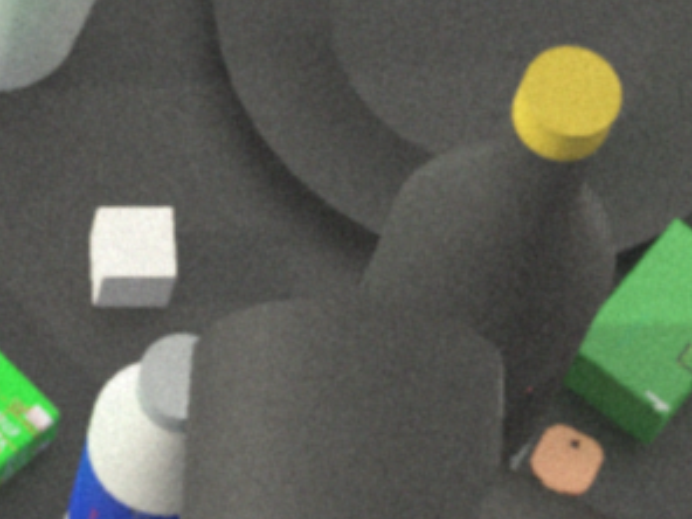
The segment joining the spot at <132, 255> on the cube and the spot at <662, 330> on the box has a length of 0.2 m.
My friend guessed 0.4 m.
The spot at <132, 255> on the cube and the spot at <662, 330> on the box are 0.2 m apart.
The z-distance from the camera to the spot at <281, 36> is 1.6 m.
